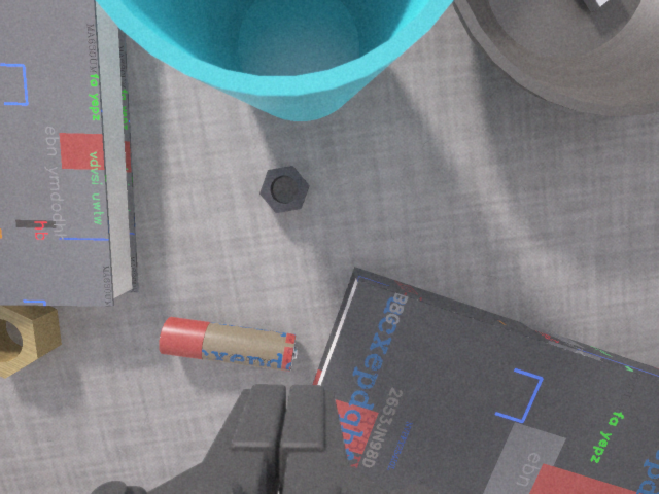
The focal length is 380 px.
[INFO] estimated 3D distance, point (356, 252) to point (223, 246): 53 millimetres.
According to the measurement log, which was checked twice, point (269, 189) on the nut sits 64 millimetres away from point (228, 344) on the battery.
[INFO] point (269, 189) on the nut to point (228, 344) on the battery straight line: 64 millimetres.
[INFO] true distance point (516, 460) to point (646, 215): 118 millimetres.
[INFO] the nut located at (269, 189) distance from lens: 149 millimetres.
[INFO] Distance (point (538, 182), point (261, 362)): 138 millimetres.
